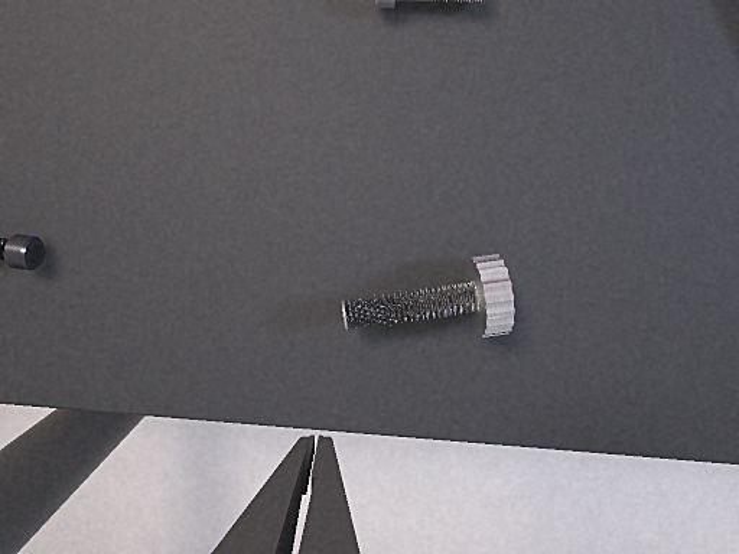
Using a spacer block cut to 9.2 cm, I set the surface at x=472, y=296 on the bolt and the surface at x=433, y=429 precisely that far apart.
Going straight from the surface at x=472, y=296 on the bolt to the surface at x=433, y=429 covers 9.2 cm.
